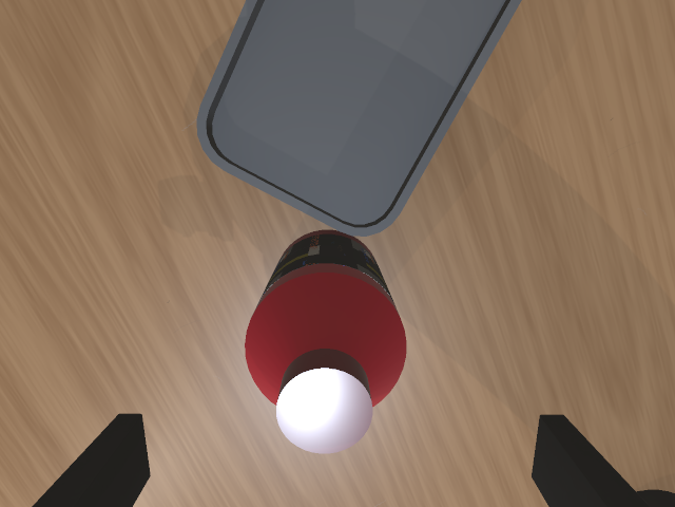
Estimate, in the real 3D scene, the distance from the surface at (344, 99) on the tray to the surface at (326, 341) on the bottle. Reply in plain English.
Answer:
It's about 14.9 cm.
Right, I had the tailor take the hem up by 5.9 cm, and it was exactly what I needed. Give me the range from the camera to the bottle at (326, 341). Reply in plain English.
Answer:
I'd estimate 14.1 cm.
